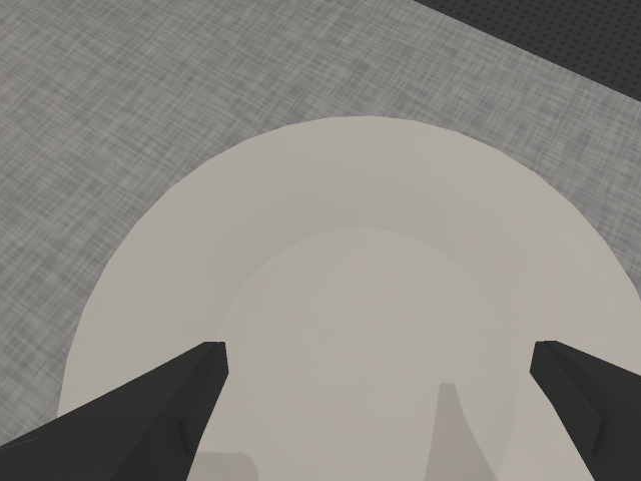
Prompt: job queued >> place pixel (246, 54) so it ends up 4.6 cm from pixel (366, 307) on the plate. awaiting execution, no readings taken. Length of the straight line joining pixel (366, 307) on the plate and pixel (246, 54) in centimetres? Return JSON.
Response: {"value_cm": 14.6}

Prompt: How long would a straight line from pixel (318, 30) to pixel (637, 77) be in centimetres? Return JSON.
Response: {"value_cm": 150.4}

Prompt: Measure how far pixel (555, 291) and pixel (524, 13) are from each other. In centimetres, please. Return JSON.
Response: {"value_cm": 155}

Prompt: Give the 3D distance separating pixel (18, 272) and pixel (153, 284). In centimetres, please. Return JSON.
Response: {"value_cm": 7.1}

